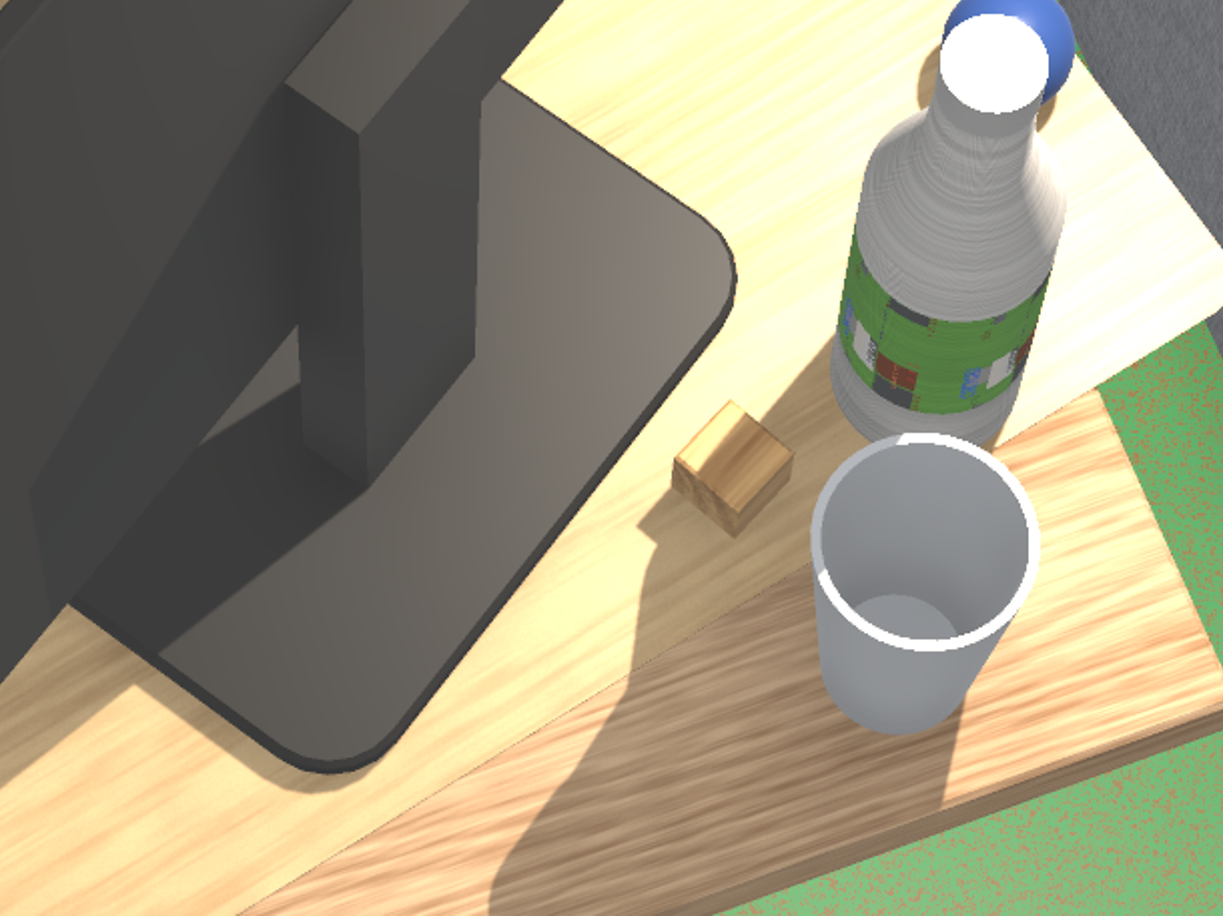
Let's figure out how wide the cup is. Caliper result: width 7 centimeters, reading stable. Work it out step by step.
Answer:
True size ~ 7.0 cm (from the question)
No estimate is needed, so the answer is 7.0 cm.
